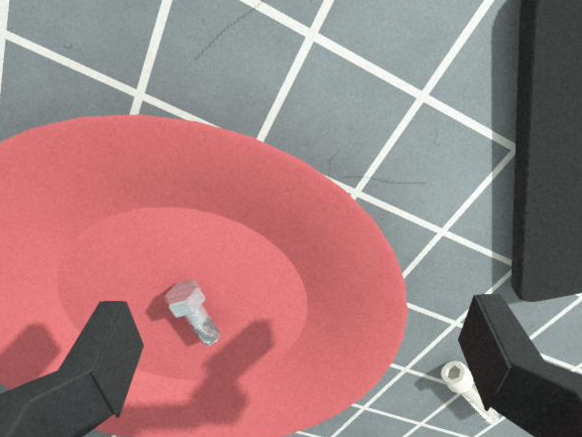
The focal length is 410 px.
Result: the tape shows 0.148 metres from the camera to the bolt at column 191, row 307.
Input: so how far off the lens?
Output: You said it's 0.148 metres.
